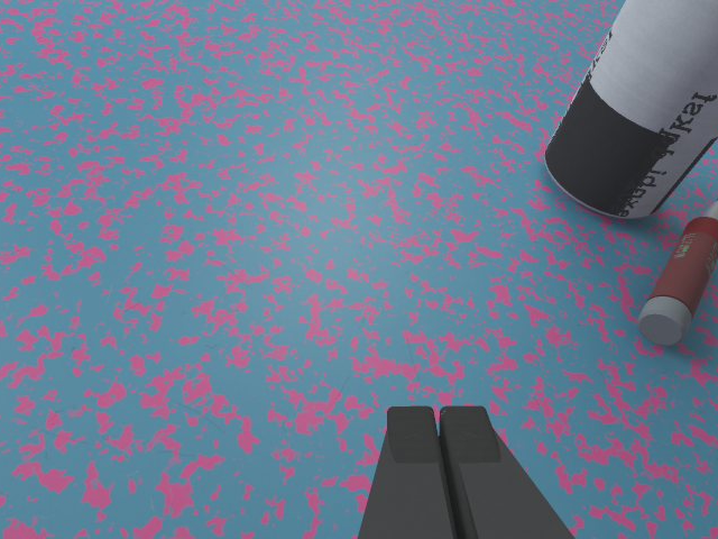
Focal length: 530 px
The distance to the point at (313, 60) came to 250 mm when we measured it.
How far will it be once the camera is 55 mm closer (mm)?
195
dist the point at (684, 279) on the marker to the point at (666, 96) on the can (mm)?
61
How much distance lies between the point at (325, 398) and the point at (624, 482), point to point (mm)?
85
